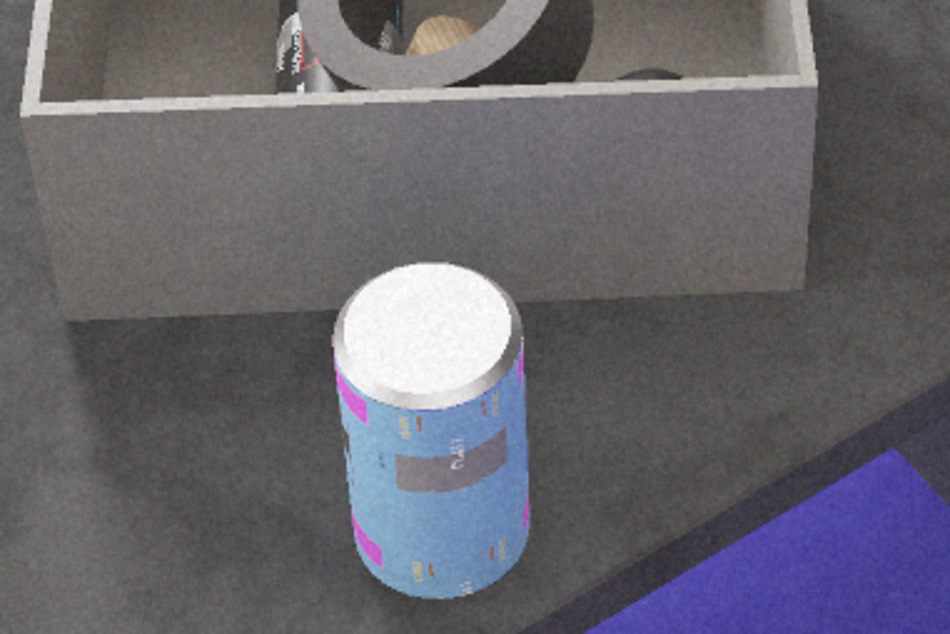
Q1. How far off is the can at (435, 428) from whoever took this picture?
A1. Estimated at 97.8 cm.

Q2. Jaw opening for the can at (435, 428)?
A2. Somewhere near 6.3 cm.

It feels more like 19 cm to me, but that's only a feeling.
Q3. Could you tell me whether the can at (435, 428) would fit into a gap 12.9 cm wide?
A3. Yes.

